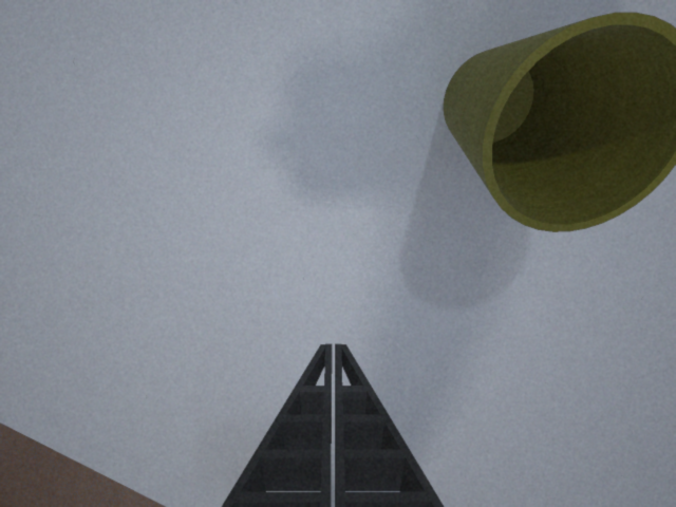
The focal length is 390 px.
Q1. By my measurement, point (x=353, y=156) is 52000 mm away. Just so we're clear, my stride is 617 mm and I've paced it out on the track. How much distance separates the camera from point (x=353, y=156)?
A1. It looks closer to 211 mm, so I'd double-check that 52000 mm.

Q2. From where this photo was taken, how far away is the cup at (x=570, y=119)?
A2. roughly 171 mm

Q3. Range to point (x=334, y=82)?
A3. roughly 193 mm

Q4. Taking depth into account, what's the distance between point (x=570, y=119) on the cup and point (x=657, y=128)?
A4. roughly 42 mm

